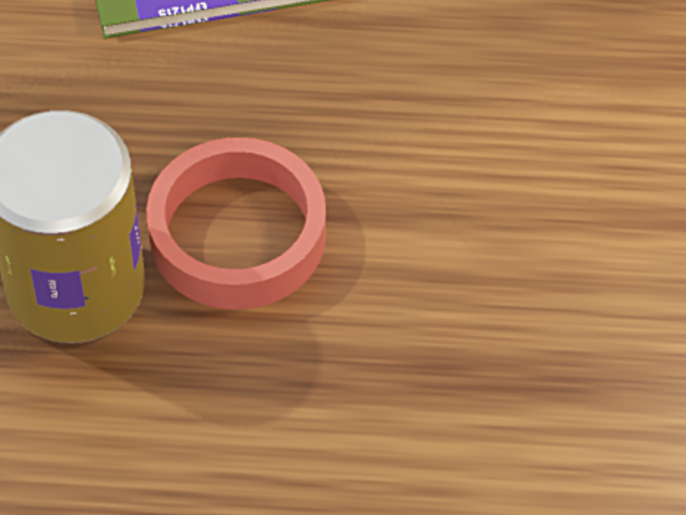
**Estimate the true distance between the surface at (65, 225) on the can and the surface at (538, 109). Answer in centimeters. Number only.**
30.8

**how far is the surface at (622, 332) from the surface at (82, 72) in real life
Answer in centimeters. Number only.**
34

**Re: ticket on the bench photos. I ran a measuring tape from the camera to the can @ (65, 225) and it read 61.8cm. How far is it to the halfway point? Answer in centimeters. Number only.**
30.9

